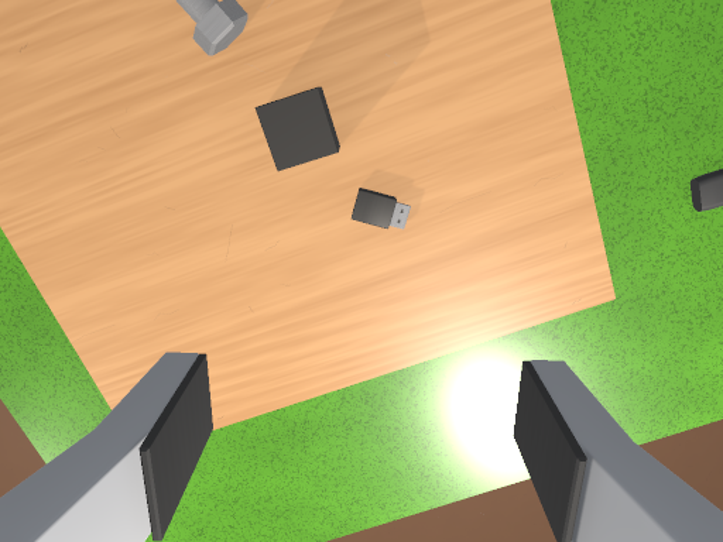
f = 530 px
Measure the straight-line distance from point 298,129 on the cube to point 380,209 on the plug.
Approx. 2.7 in
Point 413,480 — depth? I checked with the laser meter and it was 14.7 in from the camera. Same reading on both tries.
14.7 in
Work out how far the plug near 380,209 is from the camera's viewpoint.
Approx. 11.9 in
